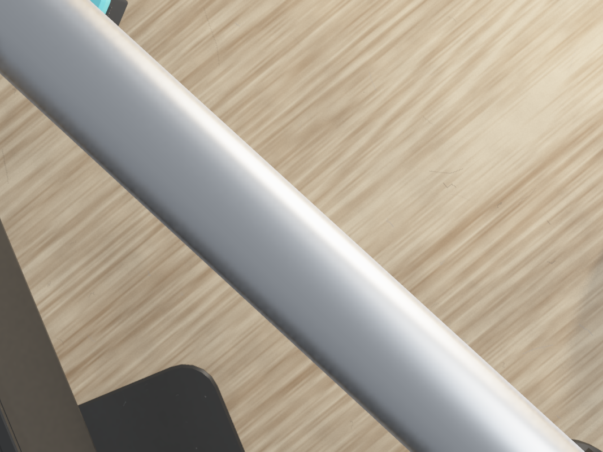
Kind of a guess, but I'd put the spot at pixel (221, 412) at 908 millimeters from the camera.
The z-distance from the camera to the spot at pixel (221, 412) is 1587 millimeters.
